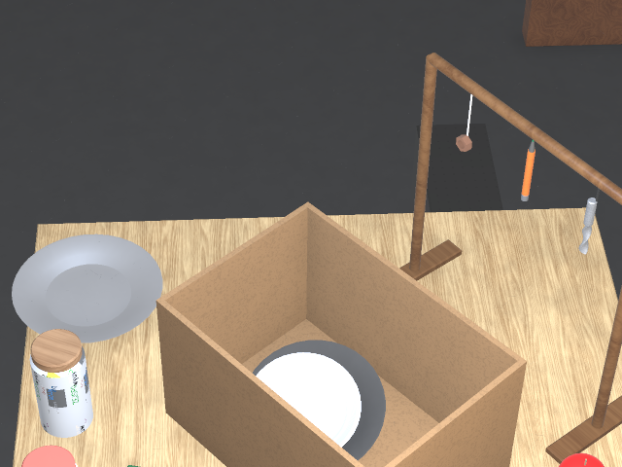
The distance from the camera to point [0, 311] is 344 centimeters.
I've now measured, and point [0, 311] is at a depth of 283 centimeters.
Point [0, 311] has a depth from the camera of 283 centimeters.
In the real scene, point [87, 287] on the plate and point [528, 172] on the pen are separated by 56 centimeters, point to point.
